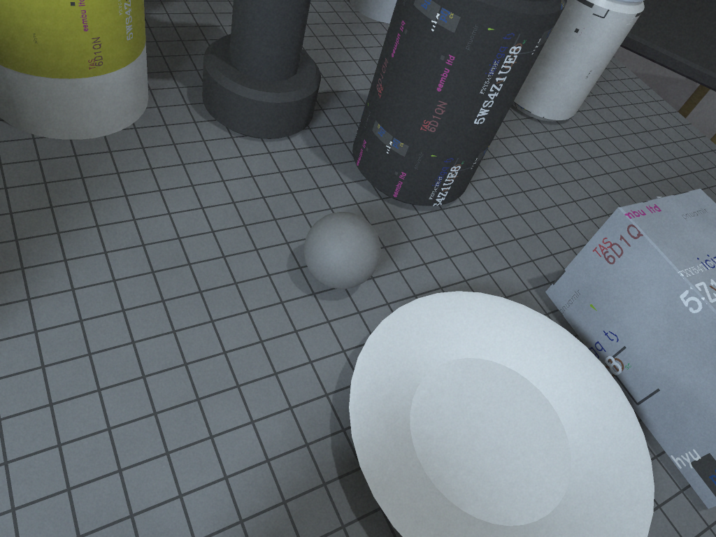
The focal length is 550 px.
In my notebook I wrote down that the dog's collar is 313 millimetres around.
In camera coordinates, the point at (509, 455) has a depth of 255 millimetres.
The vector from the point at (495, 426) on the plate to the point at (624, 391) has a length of 85 millimetres.
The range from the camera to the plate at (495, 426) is 263 millimetres.
